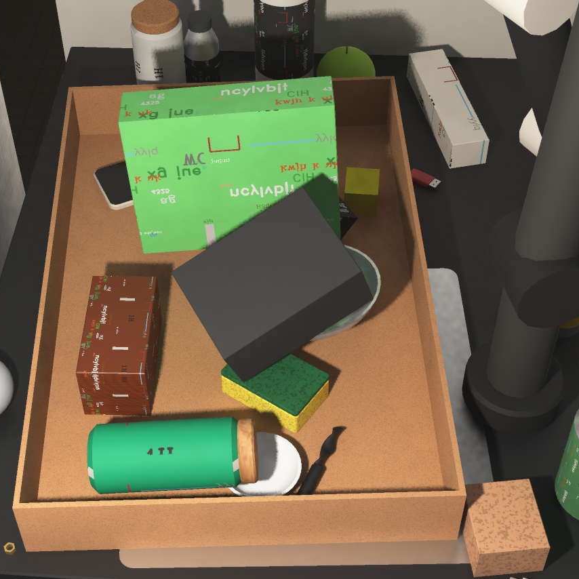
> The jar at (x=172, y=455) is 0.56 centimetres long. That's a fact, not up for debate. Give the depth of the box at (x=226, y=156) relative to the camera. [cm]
118 centimetres
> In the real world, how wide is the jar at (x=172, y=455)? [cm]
6 centimetres
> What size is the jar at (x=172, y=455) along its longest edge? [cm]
I think there's been a mix-up: it looks like 15 centimetres, not 0.56 centimetres.
